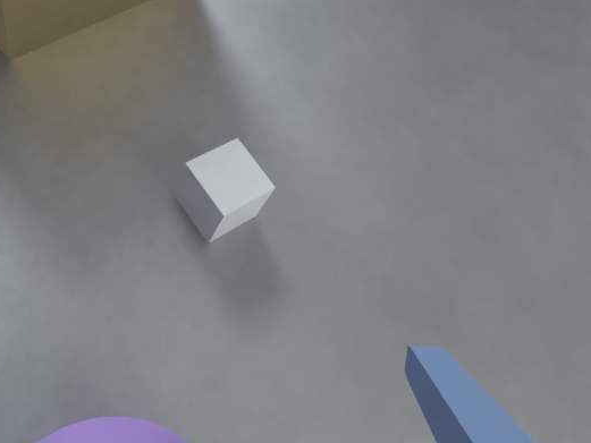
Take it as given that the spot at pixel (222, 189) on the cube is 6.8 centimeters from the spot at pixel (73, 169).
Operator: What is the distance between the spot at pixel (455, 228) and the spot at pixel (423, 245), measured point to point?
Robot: 2.4 centimeters
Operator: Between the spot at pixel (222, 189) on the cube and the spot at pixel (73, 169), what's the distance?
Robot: 6.8 centimeters
